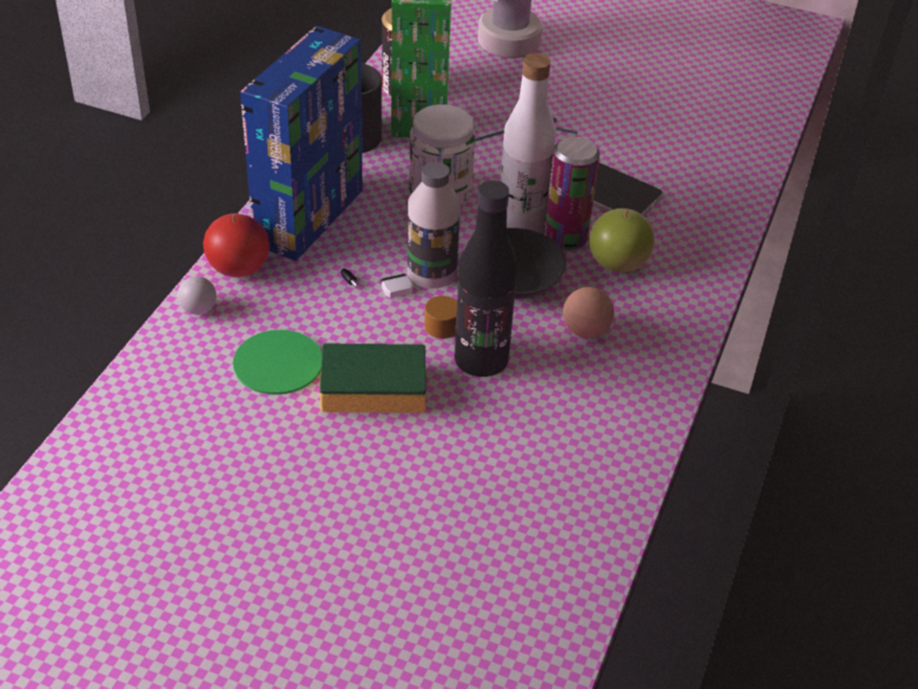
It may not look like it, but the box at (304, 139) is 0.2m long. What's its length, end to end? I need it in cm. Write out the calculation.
Actual size = 20.0 cm (your figure)
Answer: 20.0 cm
